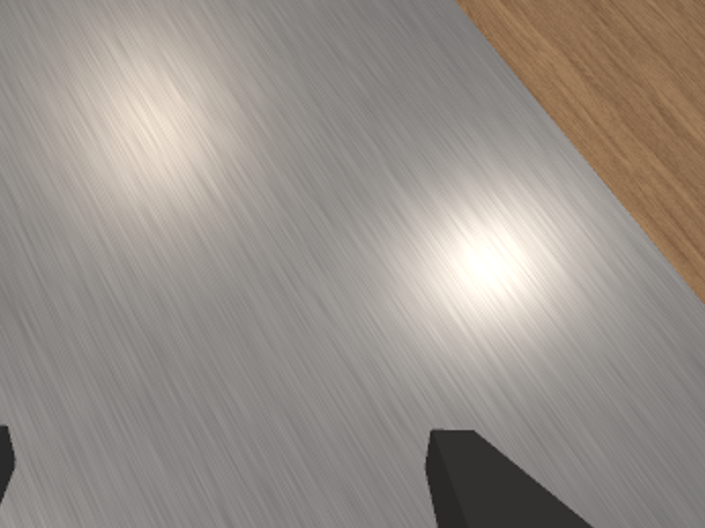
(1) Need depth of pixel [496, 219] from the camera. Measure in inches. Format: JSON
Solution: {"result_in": 13.3}
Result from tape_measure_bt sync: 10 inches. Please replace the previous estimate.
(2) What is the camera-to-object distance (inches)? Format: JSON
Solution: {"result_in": 10}
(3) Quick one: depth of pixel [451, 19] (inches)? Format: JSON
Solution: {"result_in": 11.1}
